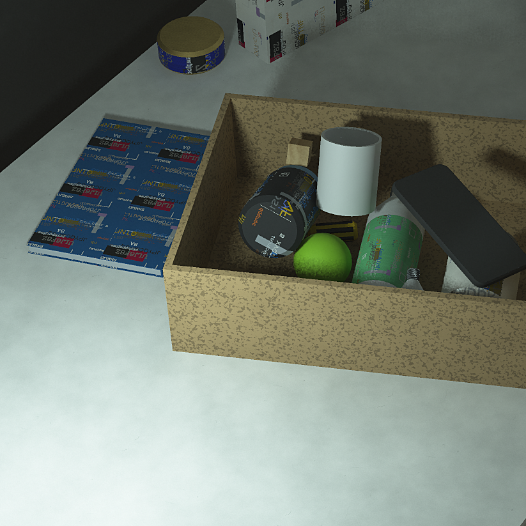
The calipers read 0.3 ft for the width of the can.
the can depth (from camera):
8.8 ft
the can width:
0.3 ft
